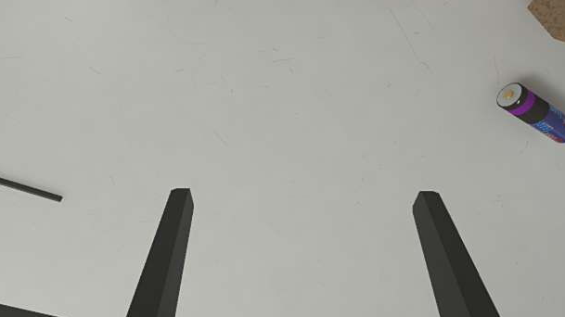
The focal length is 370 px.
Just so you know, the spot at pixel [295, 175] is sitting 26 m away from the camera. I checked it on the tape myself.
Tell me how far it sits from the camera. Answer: That 26 m doesn't fit this picture. I'd estimate 26 centimetres.
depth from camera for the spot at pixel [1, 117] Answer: 22.8 centimetres
